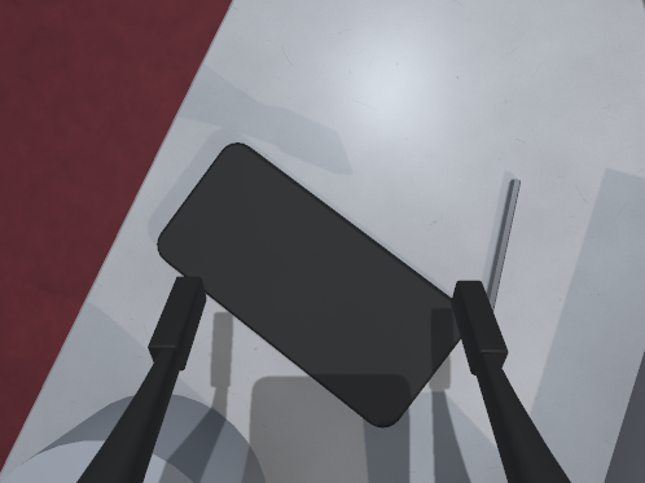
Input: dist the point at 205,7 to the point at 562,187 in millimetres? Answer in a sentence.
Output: It comes to 1154 mm.
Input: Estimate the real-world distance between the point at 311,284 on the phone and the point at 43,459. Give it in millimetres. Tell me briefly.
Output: Just about 125 mm.
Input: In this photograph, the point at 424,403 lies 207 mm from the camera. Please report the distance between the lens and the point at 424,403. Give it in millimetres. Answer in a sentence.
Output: That's 207 mm.
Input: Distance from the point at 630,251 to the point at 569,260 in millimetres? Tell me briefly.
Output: Straight line: 27 mm.
